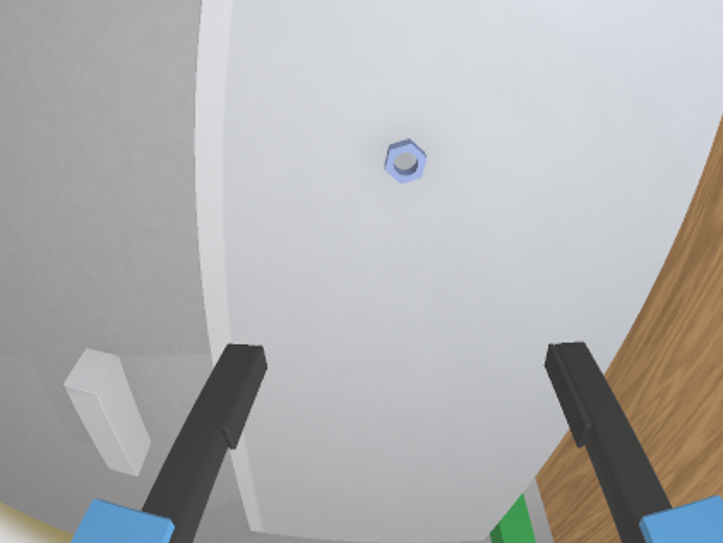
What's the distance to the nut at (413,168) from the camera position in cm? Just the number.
35.8
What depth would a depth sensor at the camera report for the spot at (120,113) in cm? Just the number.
111.1
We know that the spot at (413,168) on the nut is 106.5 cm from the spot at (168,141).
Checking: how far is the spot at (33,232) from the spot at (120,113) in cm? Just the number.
68.6
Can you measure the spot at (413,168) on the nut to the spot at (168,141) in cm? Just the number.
106.5
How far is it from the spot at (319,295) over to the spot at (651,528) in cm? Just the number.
39.6
